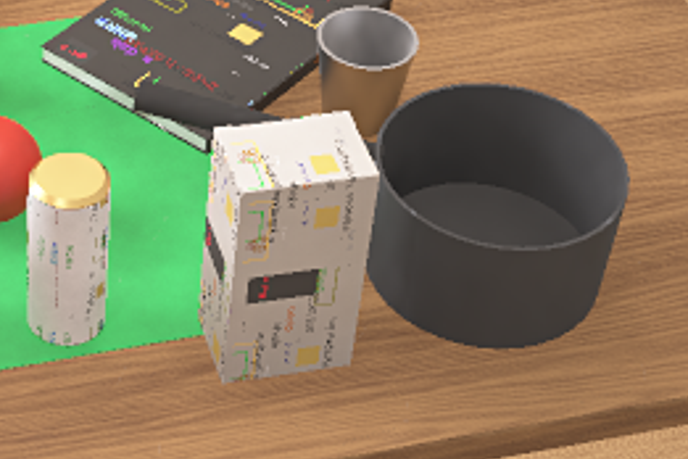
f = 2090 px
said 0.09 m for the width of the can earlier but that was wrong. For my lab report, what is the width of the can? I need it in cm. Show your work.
Distance ~ 134.8 cm
Endpoints: (30, 248), (107, 250)
Span in the image = sqrt((107 - 30)**2 + (250 - 248)**2) = 77 px
Actual span = distance * span in the image / focal length = 134.8 * 77 / 2090 = 5.0 cm
